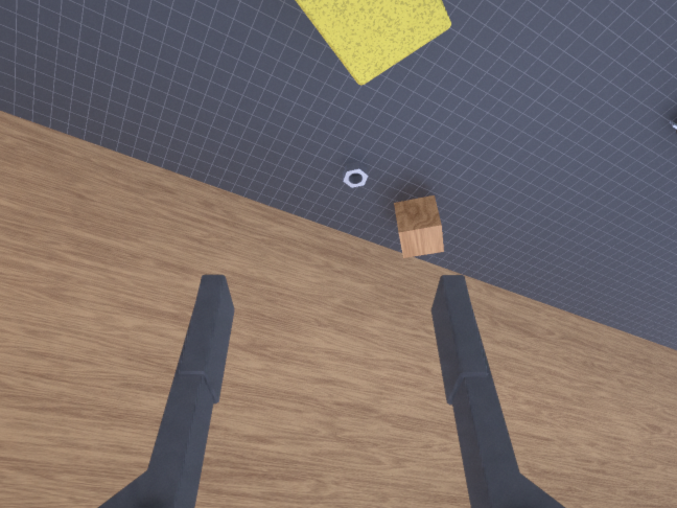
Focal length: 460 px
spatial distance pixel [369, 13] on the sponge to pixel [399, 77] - 8cm.
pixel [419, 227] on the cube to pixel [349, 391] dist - 39.3cm.
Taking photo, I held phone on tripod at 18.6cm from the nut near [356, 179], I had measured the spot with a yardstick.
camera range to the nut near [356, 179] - 18.6cm.
